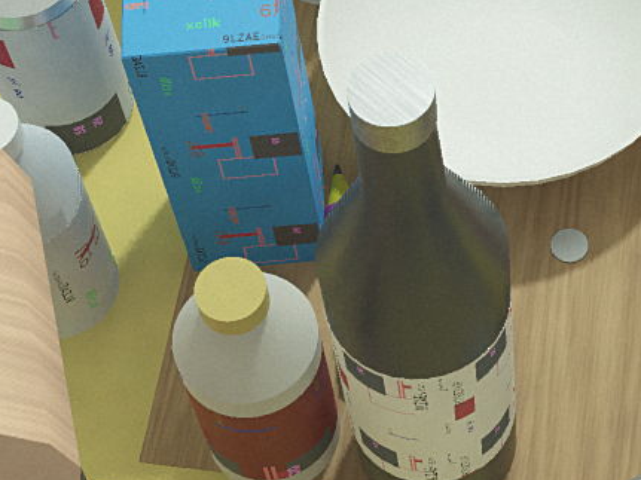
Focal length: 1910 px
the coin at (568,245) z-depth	37.3 inches.
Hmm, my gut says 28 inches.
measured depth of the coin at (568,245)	37.3 inches.
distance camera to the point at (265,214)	36.1 inches.
